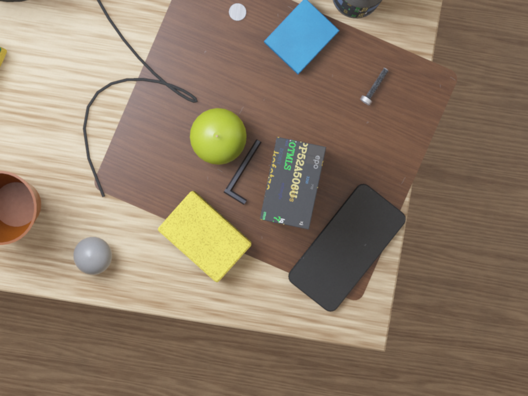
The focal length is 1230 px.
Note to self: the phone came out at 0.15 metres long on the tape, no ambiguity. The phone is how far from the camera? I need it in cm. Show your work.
Real size = 15.0 cm (from the question)
Opposite edges: (308, 296), (385, 198)
Size in pixels = √((385 − 308)² + (296 − 198)²) = 125 px
Distance from the camera = focal length × real size ÷ size in pixels = 1230 × 15.0 ÷ 125 = 147.6 cm
